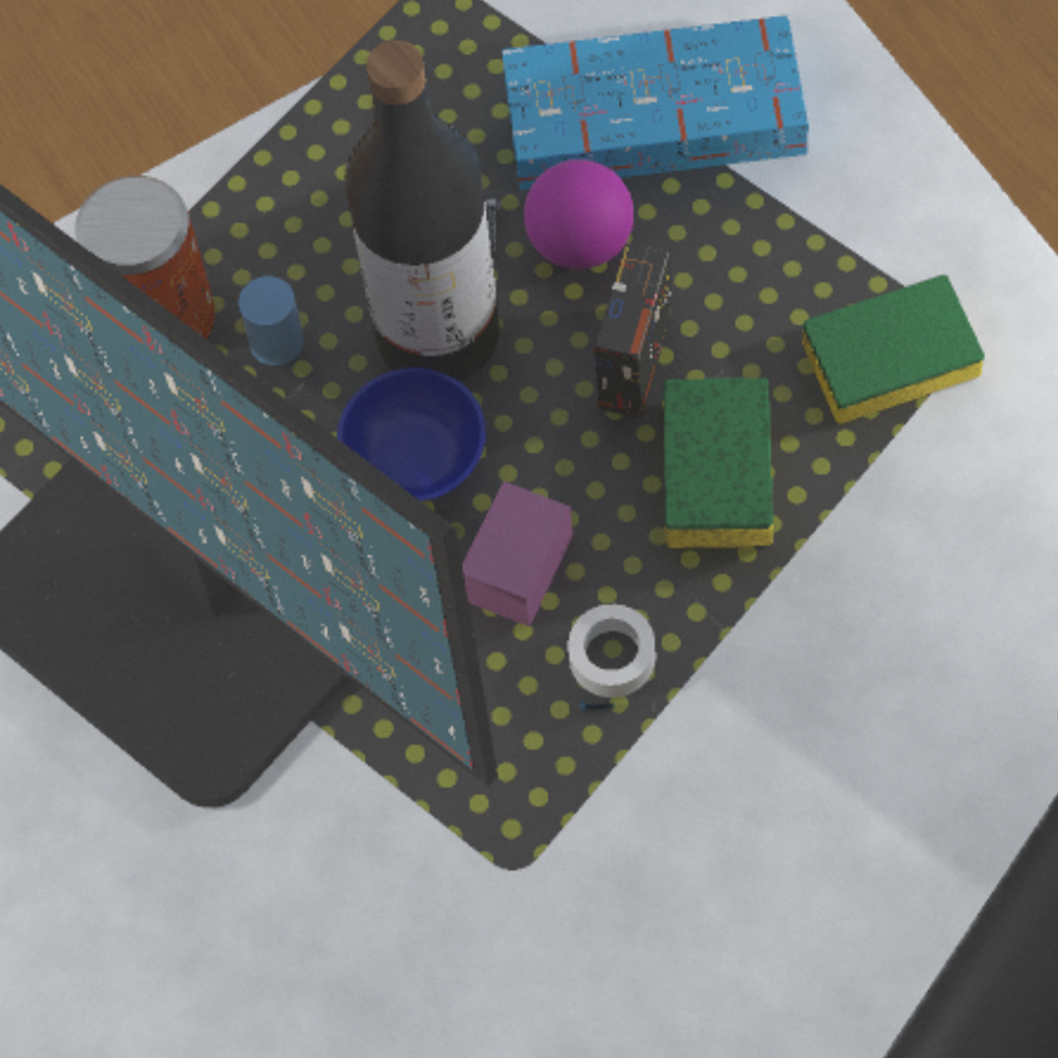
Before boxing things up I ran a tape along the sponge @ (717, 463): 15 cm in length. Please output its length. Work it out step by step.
Real size = 15.0 cm (as stated)
So the length is 15.0 cm.
